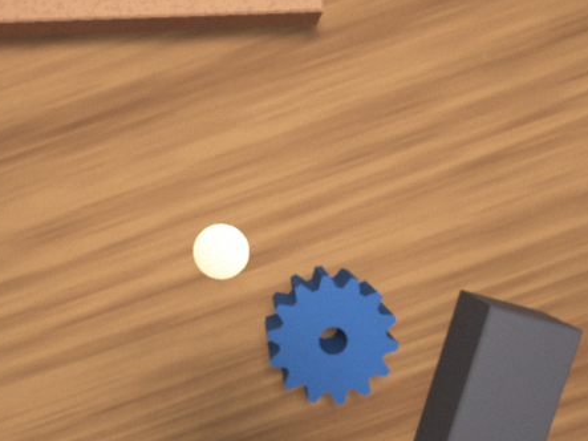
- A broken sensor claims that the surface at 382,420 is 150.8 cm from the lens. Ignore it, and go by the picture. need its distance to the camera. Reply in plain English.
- Roughly 25 cm.
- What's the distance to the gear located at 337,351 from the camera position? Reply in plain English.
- Estimated at 22.6 cm.
